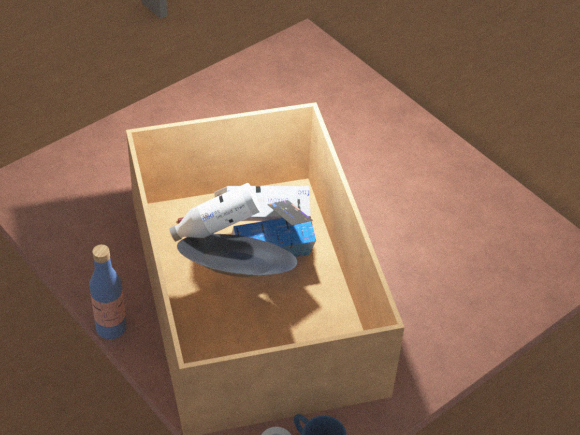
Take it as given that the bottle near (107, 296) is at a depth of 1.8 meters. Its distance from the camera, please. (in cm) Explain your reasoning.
Depth = 180.0 cm (given)
So the depth is 180.0 cm.
